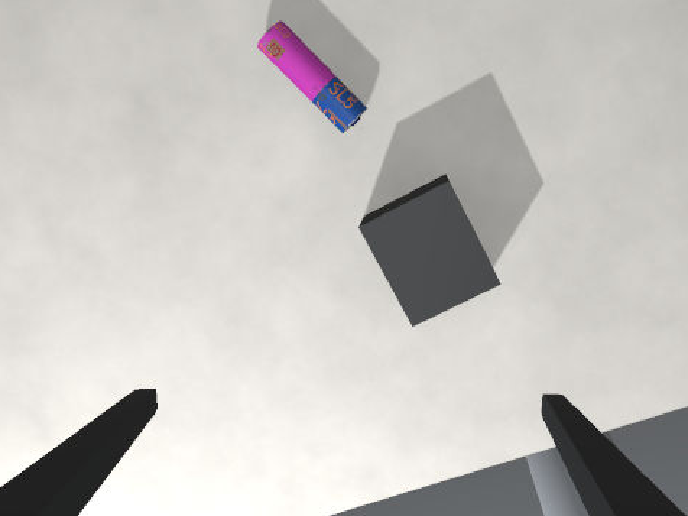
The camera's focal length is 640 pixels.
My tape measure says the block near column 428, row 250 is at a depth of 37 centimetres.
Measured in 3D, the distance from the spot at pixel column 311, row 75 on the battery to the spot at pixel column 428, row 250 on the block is 12.2 centimetres.
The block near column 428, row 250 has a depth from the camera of 37 centimetres.
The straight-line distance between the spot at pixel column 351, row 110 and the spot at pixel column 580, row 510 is 37.3 centimetres.
